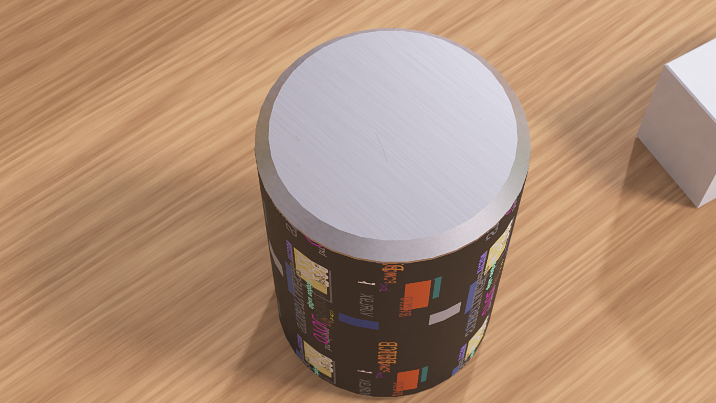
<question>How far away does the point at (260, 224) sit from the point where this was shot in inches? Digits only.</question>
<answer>16.3</answer>
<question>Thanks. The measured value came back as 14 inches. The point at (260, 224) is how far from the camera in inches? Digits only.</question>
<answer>14</answer>
